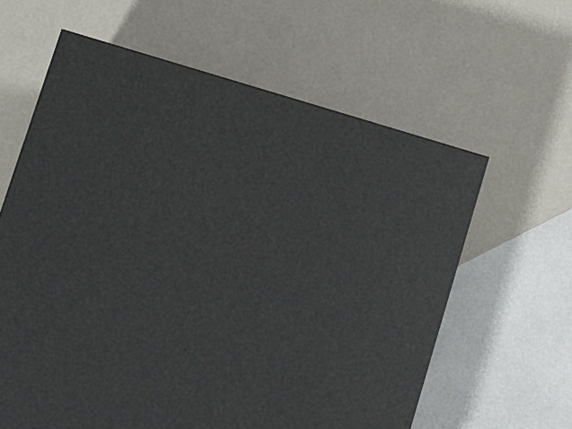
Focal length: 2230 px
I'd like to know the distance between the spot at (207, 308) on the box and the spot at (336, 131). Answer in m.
0.067
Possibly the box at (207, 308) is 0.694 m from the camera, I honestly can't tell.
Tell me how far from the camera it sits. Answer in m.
0.668
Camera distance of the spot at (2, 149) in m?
0.763
